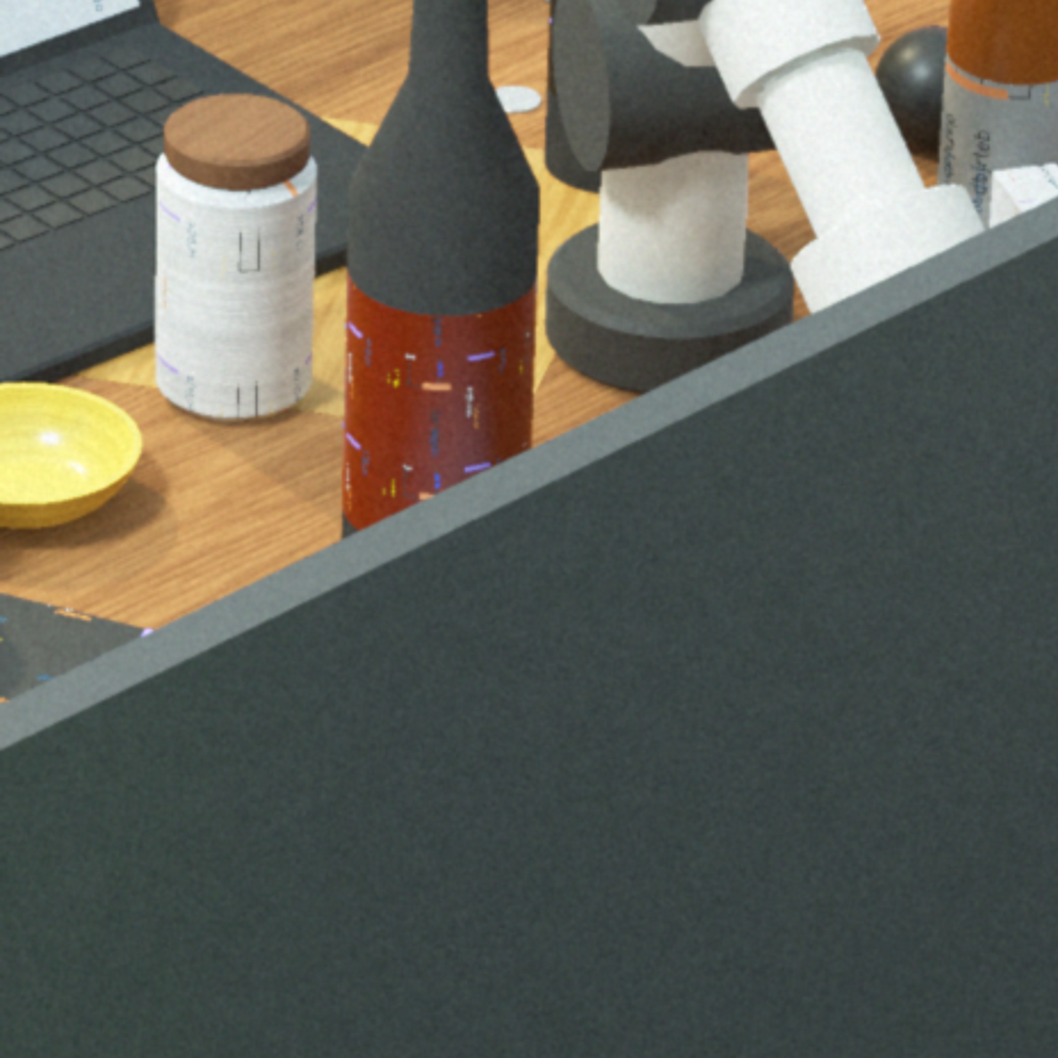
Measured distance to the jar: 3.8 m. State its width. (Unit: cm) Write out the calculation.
Distance from the camera = 380.0 cm (given)
Endpoints: (159, 256), (314, 258)
Apparent size = √((314 - 159)² + (258 - 256)²) = 155 px
Focal length ≈ 8080 px
Real size = distance from the camera · apparent size / focal length = 380.0 · 155 / 8080 = 7.3 cm
